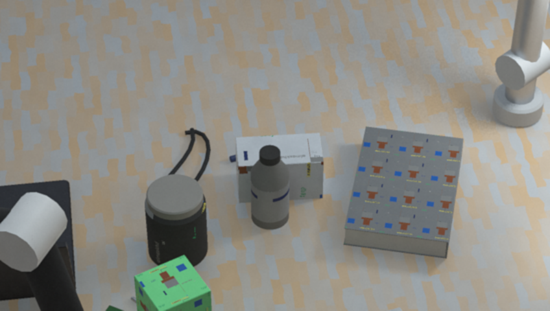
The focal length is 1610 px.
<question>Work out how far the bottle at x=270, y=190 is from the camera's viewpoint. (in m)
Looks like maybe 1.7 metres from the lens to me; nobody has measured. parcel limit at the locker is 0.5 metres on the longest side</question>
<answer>2.28</answer>
